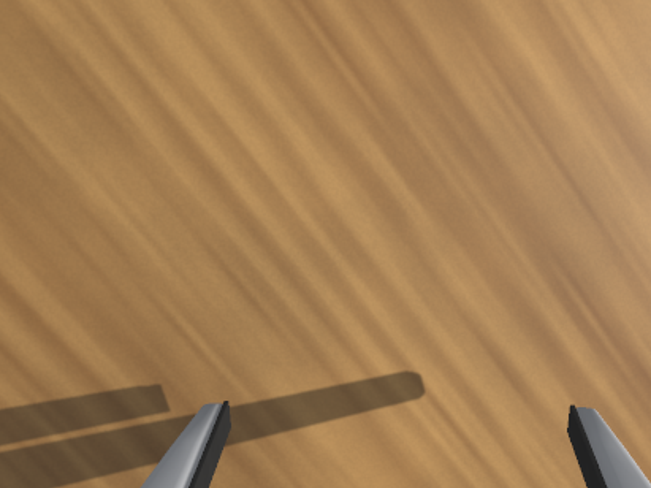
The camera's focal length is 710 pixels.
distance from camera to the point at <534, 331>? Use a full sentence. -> The range from the camera to the point at <534, 331> is 19 cm.
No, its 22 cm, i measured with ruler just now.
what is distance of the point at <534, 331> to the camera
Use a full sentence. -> Along the camera's viewing axis, the point at <534, 331> is 22 cm out.
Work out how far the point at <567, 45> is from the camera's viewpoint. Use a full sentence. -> The point at <567, 45> sits 20.5 cm from the camera.
